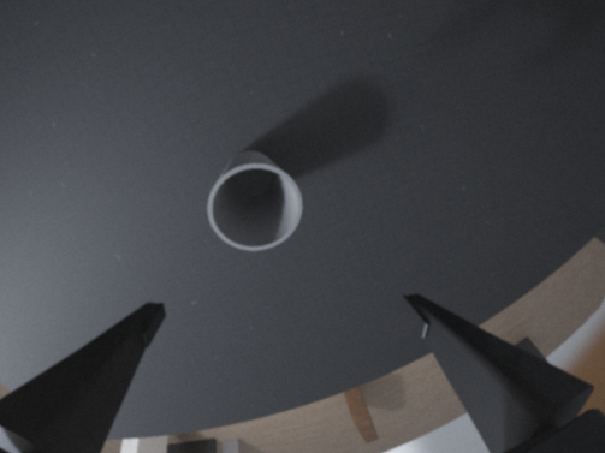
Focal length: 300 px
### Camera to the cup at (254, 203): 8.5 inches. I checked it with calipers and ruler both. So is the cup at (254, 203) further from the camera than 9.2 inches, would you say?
Nope.

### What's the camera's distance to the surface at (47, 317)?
9.4 inches.

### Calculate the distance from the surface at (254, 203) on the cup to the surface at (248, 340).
6.6 inches.

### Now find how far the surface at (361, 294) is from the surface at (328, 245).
3 inches.

